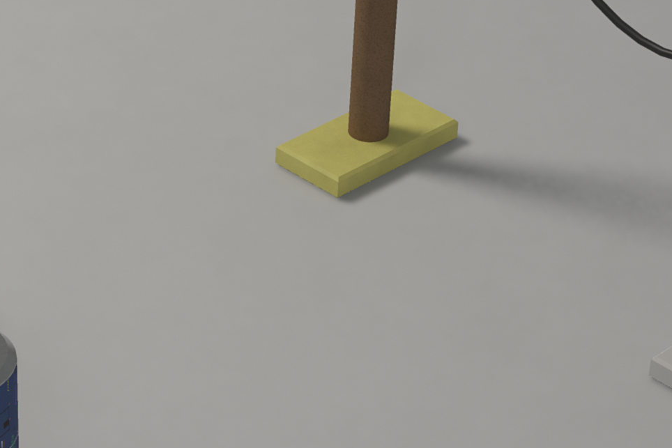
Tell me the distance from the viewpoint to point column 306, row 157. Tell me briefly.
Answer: The scene depth at point column 306, row 157 is 1.66 m.
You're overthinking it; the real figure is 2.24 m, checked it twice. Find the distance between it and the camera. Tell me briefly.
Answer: Point column 306, row 157 is at a depth of 2.24 m.
